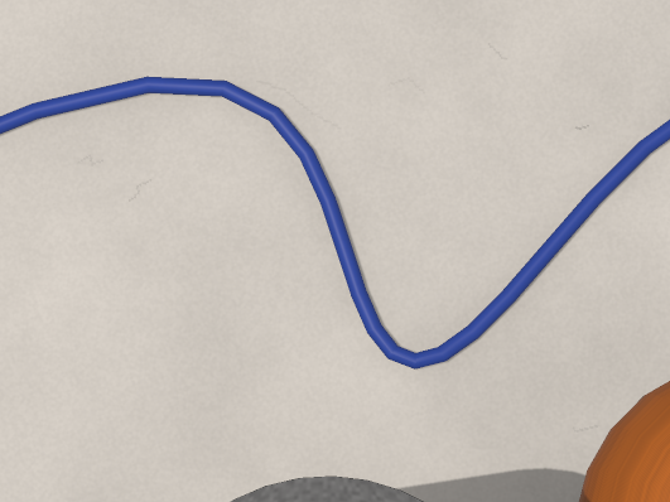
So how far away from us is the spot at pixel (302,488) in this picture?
roughly 340 millimeters
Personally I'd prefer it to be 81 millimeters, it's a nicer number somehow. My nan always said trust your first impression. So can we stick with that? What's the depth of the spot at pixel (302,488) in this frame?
roughly 340 millimeters
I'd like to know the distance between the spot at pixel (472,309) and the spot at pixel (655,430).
roughly 59 millimeters
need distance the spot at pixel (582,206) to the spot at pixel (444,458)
roughly 54 millimeters
